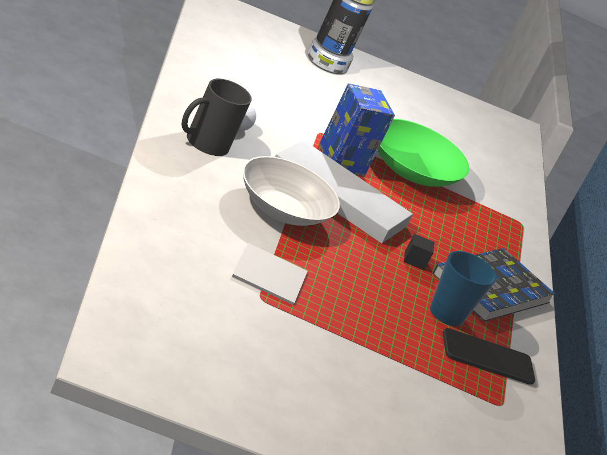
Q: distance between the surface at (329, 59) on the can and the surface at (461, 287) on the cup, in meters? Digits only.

0.77

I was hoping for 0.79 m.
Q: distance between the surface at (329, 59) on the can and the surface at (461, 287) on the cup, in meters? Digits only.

0.77

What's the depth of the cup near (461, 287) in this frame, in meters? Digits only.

2.85

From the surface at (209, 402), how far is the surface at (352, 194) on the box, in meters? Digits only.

0.68

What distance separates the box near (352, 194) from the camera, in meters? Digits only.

3.06

